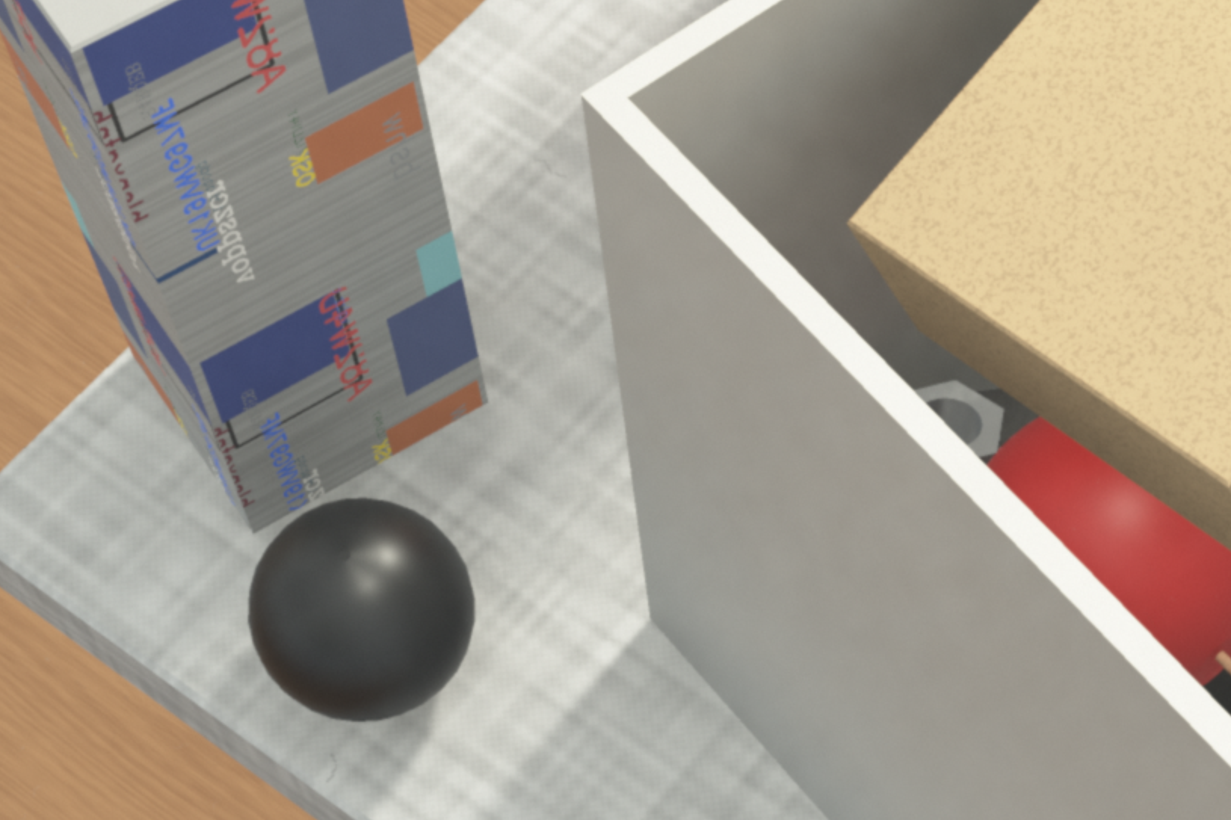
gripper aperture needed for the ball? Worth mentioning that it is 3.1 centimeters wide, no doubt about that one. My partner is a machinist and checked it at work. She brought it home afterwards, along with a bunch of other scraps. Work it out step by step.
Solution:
True size = 3.1 cm (your figure)
So the width is 3.1 cm.
